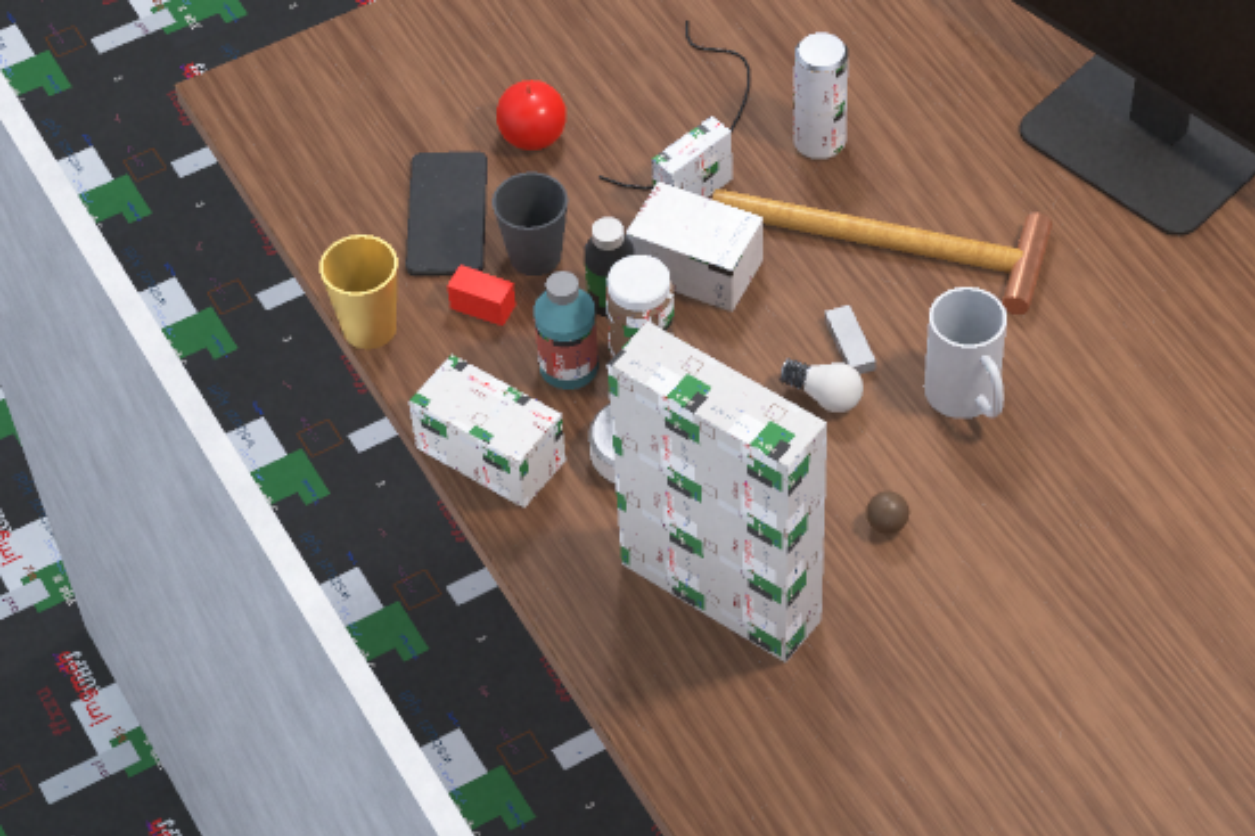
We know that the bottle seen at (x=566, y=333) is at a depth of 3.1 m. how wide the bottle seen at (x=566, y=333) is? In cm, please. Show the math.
Distance from the camera = 310.0 cm (as stated)
Edges: (536, 333), (595, 327)
Size in the image = √((595 − 536)² + (333 − 327)²) = 59 px
Focal length ≈ 2930 px
Physical size = distance from the camera × size in the image ÷ focal length = 310.0 × 59 ÷ 2930 = 6.2 cm
